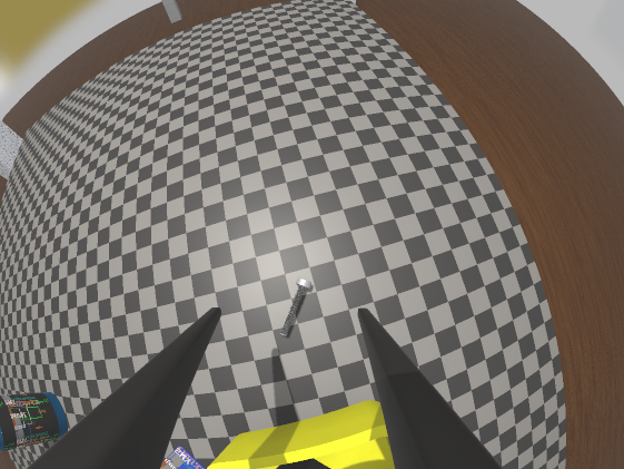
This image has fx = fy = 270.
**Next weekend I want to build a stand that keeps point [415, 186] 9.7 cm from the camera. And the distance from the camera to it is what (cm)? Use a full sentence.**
Point [415, 186] has a depth from the camera of 22.9 cm.

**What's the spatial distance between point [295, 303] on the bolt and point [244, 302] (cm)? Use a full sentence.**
Taking depth into account, point [295, 303] on the bolt and point [244, 302] are 4.3 cm apart.

